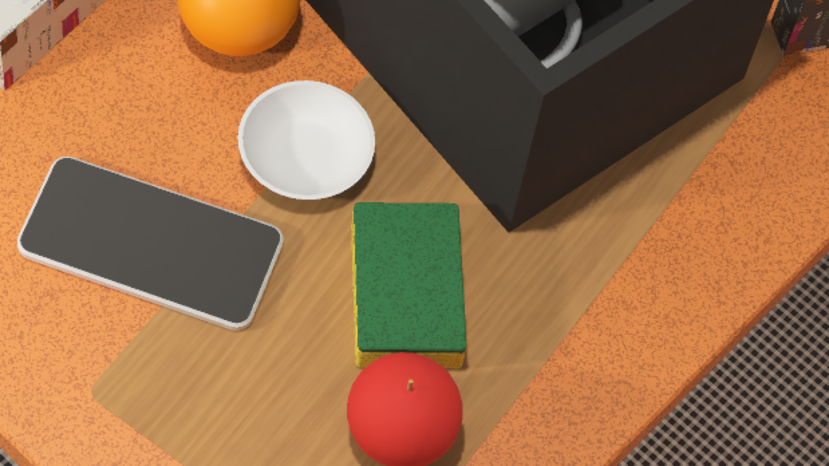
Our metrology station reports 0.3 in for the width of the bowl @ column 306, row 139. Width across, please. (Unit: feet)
That 0.3 in doesn't fit this picture. I'd estimate 0.3 ft.
